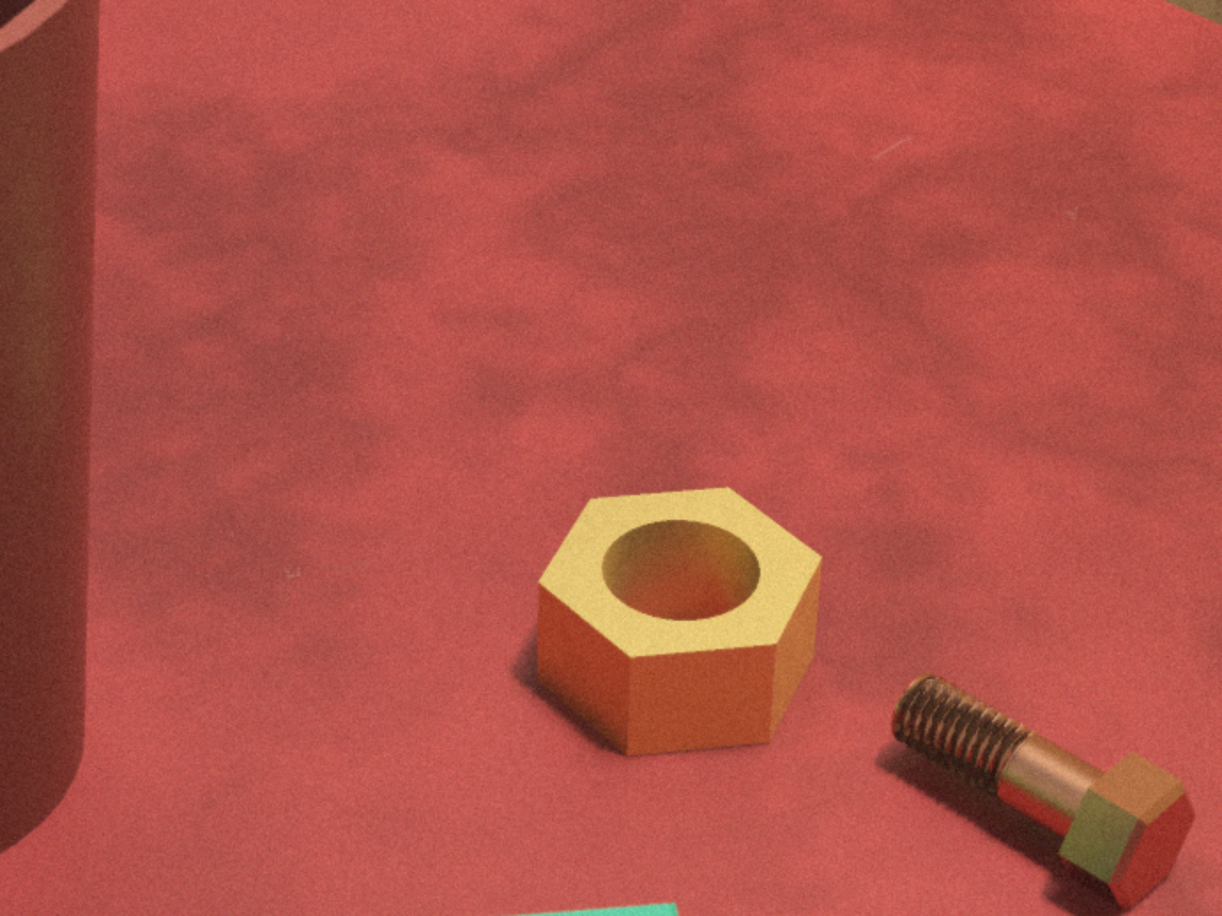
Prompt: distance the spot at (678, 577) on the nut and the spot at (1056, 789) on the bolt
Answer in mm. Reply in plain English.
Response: Straight-line distance, the spot at (678, 577) on the nut to the spot at (1056, 789) on the bolt: 63 mm.

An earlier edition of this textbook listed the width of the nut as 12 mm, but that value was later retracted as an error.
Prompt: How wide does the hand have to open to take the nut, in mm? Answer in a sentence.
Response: The span of the nut from edge to edge is 36 mm.

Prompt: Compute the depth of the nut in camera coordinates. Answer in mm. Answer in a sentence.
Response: The range from the camera to the nut is 431 mm.

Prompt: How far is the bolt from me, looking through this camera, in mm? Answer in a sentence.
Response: The range from the camera to the bolt is 395 mm.

